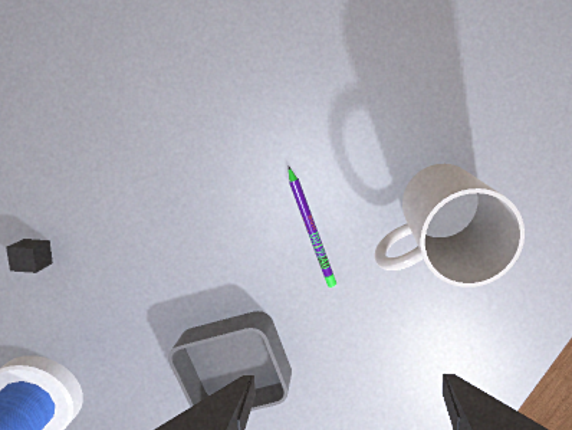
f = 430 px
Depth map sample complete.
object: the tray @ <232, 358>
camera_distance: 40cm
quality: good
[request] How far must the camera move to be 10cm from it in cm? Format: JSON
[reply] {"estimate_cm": 30}
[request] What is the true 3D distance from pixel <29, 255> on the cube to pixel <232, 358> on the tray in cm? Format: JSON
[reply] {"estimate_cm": 18.2}
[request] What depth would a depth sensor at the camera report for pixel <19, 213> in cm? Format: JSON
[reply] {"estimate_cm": 39.1}
